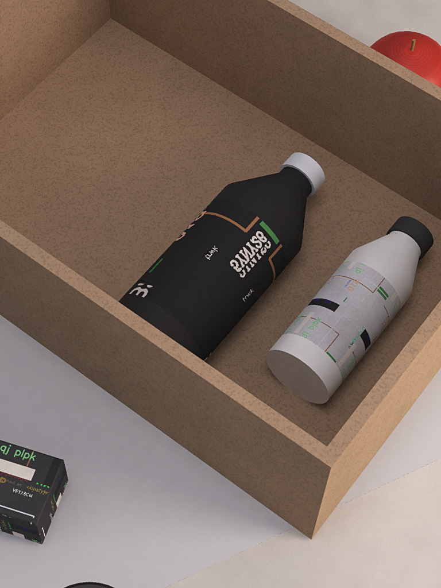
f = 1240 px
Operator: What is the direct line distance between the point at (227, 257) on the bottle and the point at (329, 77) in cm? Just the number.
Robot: 15.7
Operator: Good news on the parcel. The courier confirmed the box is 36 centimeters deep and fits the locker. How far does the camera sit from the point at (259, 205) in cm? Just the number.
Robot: 81.5
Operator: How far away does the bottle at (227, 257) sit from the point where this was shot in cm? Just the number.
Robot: 79.6
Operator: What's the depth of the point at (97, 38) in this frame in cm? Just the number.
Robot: 97
